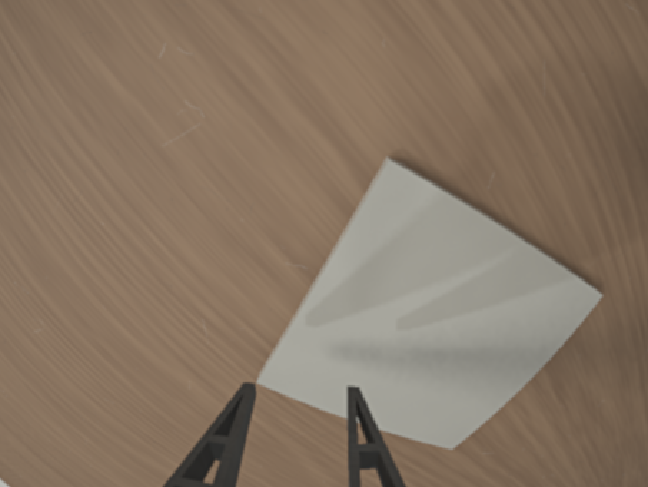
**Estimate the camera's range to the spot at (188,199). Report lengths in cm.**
12.3

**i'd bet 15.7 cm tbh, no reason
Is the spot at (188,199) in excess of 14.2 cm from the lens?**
No

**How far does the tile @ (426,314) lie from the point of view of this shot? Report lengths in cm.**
12.6

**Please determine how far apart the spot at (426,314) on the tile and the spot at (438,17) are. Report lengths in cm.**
10.1

